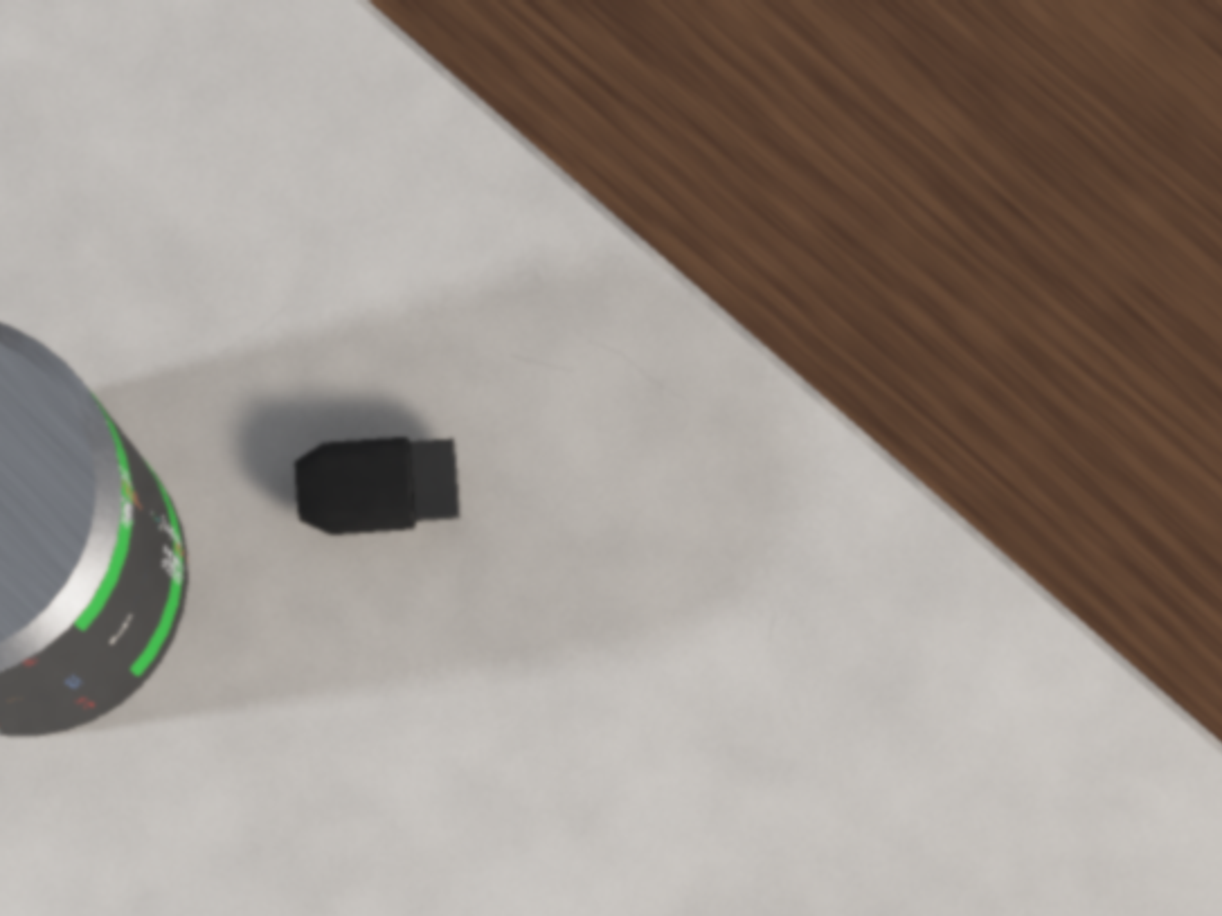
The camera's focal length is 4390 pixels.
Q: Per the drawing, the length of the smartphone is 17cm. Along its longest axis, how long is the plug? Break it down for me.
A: Distance ≈ 87.3 cm
Opposite edges: (295, 491), (457, 479)
Apparent size = √((457 - 295)² + (491 - 479)²) = 162 px
True size = distance × apparent size / focal length = 87.3 × 162 / 4390 = 3.2 cm
